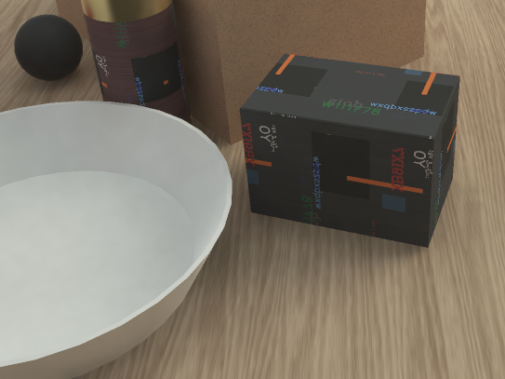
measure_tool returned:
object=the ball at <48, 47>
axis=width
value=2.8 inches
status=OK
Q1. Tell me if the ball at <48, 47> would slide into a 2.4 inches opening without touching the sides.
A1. no

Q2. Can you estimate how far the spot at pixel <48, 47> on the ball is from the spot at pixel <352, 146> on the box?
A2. 16.2 inches

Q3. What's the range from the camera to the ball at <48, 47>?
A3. 33.4 inches

